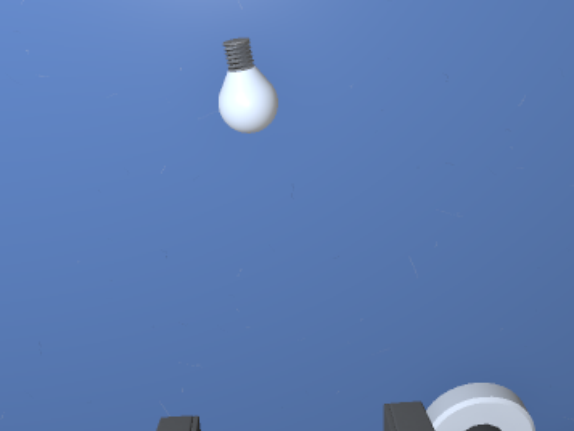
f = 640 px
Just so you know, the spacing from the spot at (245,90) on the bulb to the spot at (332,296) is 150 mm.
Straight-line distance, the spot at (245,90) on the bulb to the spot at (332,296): 150 mm.
